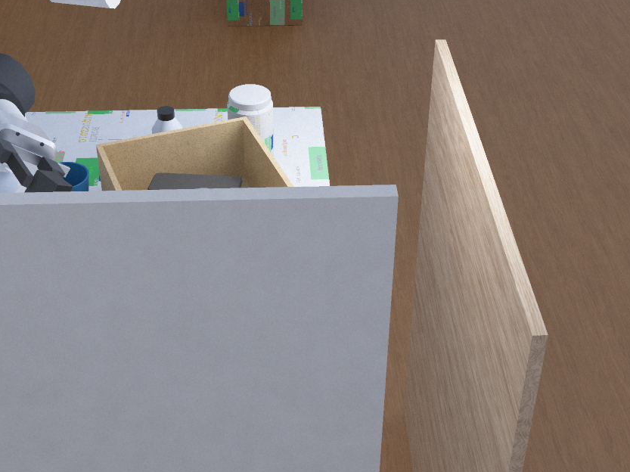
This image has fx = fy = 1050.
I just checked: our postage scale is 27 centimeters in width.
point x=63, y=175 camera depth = 126.9 centimeters
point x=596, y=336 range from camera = 285 centimeters
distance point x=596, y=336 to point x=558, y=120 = 116.5 centimeters
